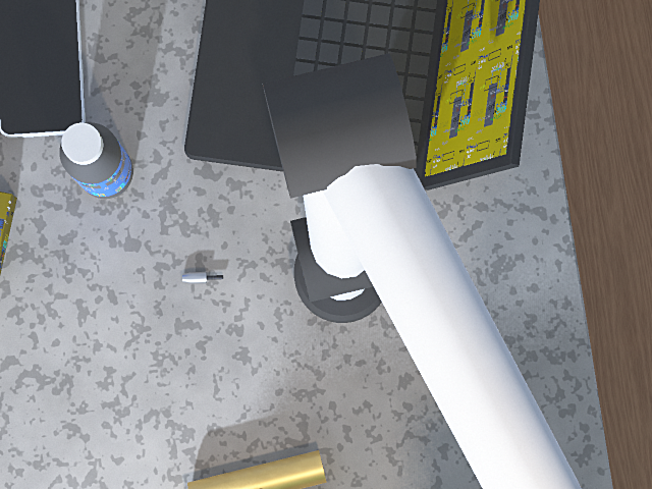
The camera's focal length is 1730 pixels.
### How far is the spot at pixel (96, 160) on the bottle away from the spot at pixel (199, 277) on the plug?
157 millimeters

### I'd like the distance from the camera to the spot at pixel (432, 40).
1455 millimeters

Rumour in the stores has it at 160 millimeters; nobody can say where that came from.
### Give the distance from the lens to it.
1455 millimeters

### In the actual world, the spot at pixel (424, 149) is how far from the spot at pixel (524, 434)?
579 millimeters

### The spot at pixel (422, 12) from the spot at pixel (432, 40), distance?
25 millimeters

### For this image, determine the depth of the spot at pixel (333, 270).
1202 millimeters

